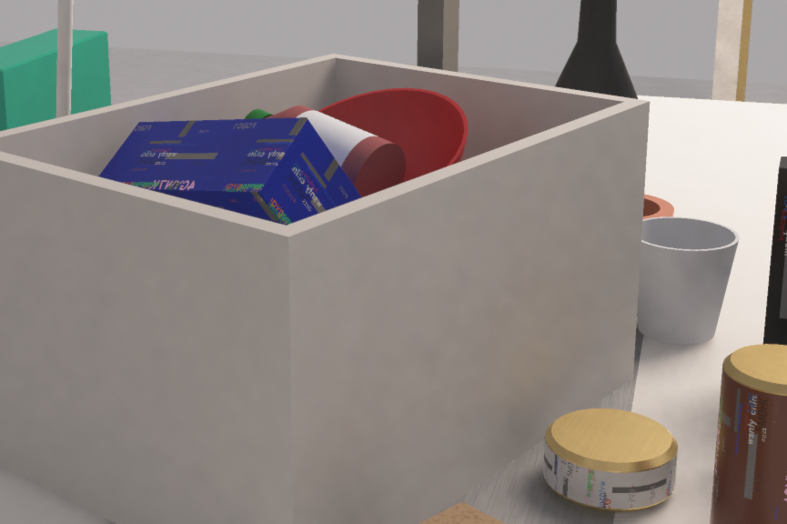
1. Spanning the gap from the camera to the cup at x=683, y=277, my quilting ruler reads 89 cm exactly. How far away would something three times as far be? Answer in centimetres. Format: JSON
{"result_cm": 267}
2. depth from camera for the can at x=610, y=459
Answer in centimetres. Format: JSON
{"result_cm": 69.5}
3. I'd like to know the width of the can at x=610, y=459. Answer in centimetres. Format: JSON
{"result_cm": 6.8}
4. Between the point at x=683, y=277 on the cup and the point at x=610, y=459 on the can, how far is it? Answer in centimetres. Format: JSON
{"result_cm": 22.8}
